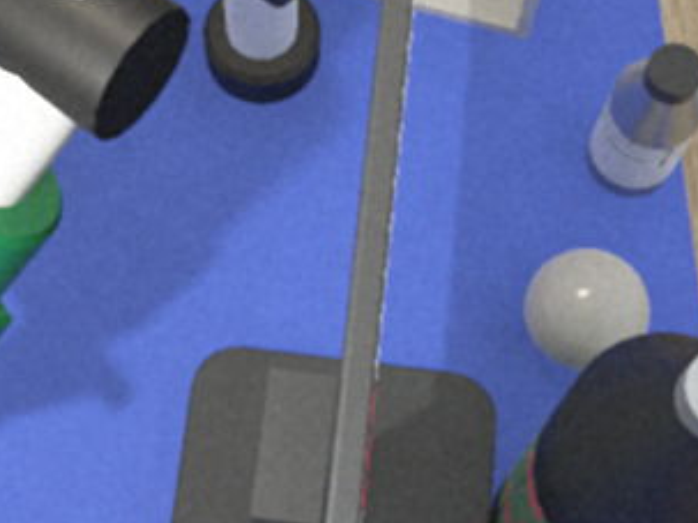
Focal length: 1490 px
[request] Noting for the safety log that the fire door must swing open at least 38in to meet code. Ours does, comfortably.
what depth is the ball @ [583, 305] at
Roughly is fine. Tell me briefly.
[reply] I'd estimate 31in.
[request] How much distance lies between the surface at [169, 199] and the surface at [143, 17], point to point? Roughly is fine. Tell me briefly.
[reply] It's about 16in.
